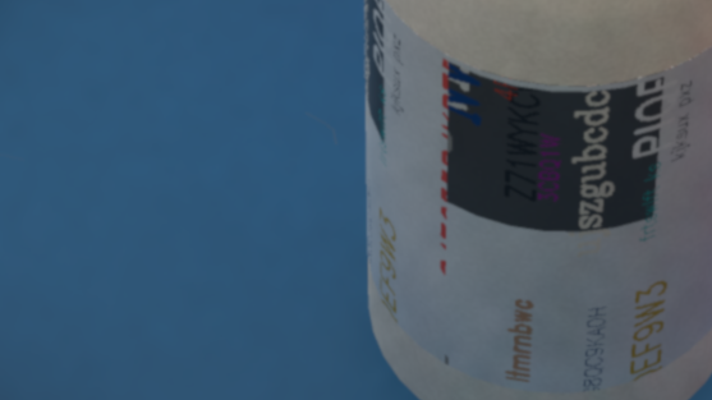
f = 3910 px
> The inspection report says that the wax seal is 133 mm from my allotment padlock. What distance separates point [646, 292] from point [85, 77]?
130 mm
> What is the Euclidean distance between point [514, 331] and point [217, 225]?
75 mm
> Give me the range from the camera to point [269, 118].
700 mm
